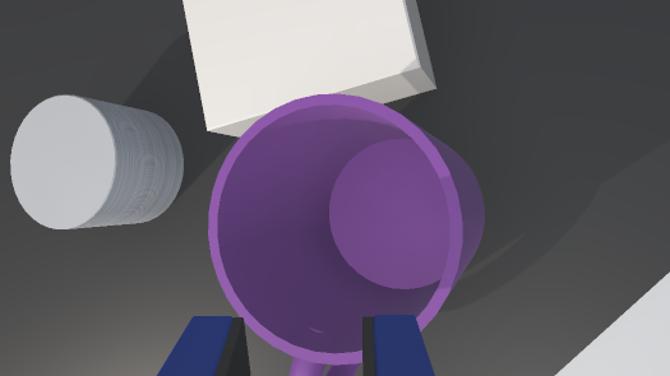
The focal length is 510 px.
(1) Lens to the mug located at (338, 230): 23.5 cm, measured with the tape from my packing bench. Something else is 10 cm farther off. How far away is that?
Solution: 33.5 cm
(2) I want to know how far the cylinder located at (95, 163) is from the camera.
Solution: Around 22.6 cm
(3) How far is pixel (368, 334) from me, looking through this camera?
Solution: Around 10.8 cm
